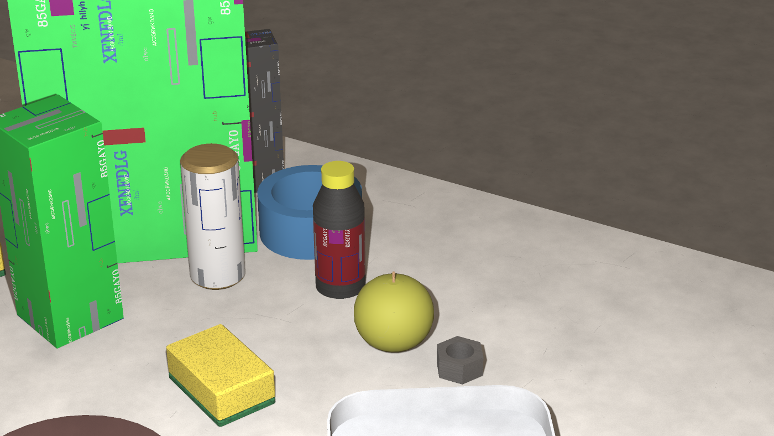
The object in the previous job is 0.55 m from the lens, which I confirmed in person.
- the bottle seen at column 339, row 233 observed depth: 1.45 m
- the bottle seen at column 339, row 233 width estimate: 0.05 m
